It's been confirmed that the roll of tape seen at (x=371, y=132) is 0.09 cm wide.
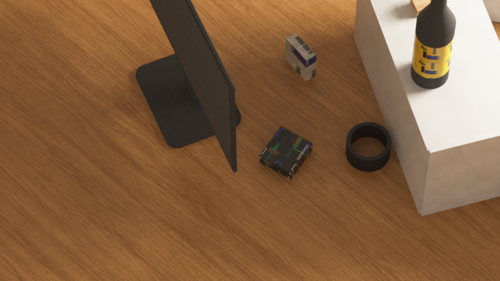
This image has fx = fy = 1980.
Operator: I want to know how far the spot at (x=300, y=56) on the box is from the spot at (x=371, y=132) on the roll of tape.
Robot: approx 0.22 meters
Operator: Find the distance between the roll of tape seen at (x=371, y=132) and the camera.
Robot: The depth is 4.17 meters.
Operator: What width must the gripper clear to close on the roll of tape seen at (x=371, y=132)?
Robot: About 0.09 meters, going by the photo. Is 0.09 cm a typo?
